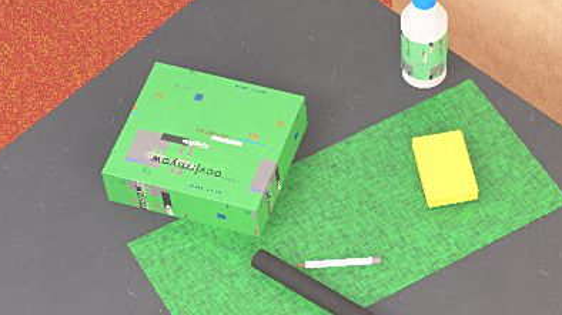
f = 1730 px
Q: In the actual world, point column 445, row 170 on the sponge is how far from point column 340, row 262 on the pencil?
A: 0.18 metres.
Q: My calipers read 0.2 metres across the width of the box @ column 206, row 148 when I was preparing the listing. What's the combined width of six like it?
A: 1.2 metres.
